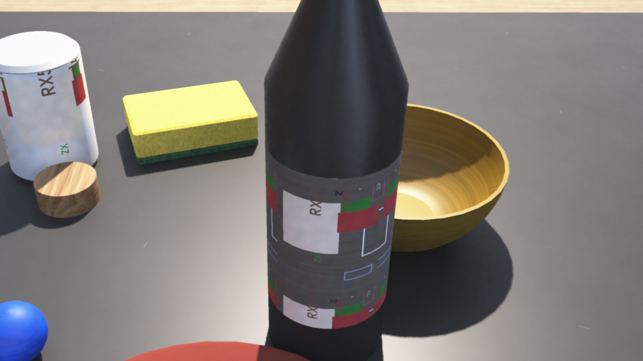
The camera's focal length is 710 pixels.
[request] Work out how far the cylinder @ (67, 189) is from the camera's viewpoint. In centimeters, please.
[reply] Roughly 56.5 cm.
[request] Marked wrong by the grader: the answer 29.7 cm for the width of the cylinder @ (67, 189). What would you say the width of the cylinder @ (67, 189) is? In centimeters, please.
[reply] Roughly 4.8 cm.
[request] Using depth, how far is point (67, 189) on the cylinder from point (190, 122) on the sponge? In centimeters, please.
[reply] Roughly 12.4 cm.
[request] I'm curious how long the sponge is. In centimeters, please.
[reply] Roughly 11.4 cm.
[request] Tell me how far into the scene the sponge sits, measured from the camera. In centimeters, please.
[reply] Roughly 63.3 cm.
